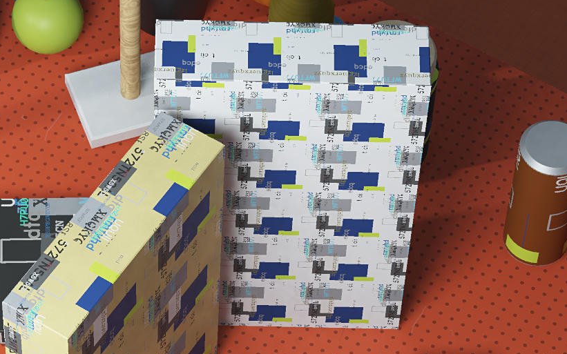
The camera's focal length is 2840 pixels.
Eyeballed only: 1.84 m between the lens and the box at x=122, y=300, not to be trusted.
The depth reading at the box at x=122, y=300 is 1.95 m.
